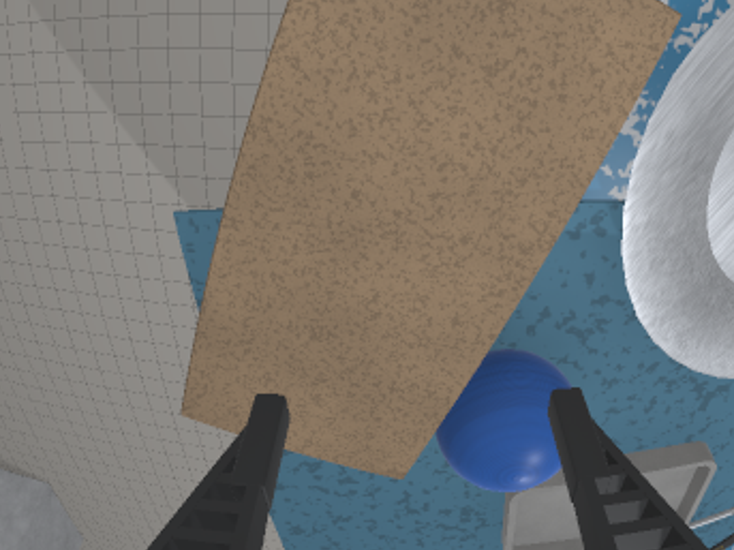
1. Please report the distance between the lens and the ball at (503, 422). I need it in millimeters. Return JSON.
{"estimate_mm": 212}
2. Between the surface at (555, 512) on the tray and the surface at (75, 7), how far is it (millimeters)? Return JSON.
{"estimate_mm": 974}
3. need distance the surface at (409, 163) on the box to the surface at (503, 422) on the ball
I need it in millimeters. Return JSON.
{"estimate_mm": 114}
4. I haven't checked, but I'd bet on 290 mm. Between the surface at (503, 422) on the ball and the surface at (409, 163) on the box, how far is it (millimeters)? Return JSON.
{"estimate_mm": 114}
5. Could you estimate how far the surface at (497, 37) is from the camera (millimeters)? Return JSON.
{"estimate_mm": 137}
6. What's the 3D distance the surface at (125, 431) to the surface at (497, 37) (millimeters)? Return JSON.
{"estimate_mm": 1475}
